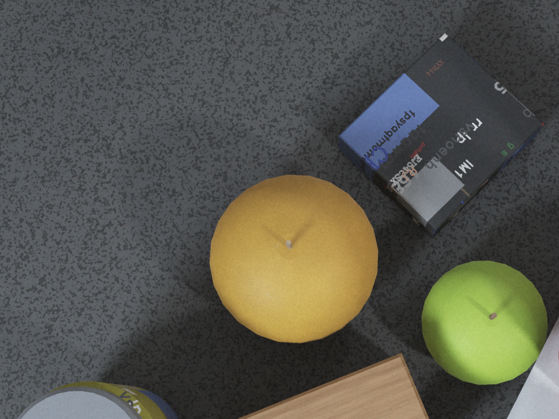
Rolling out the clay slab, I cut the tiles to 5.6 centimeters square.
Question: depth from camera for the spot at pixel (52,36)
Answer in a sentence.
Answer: The depth of the spot at pixel (52,36) is 60 centimeters.

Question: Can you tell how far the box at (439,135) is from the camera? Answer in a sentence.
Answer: The box at (439,135) is at a depth of 54.4 centimeters.

